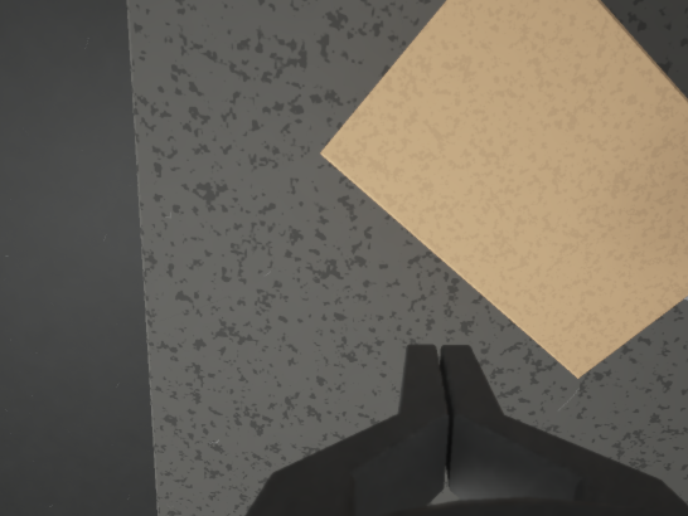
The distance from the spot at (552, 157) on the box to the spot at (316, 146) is 9 centimeters.
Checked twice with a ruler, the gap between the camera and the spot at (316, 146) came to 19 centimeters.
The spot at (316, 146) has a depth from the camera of 19 centimeters.
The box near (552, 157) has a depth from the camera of 12 centimeters.
